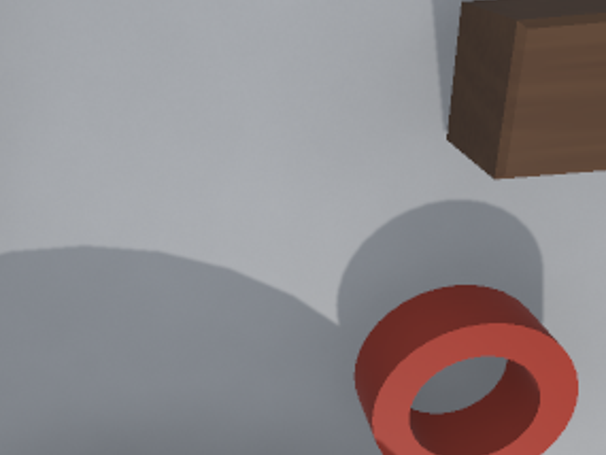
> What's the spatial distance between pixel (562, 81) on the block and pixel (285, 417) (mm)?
110 mm
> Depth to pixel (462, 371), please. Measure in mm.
204 mm
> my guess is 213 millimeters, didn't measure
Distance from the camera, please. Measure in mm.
204 mm
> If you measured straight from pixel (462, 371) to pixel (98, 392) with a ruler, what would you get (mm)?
99 mm
